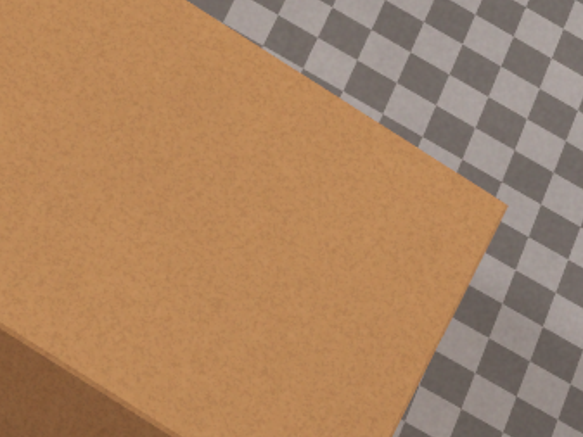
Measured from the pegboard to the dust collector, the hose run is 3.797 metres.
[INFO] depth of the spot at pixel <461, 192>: 0.673 metres
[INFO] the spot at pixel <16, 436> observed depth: 0.631 metres
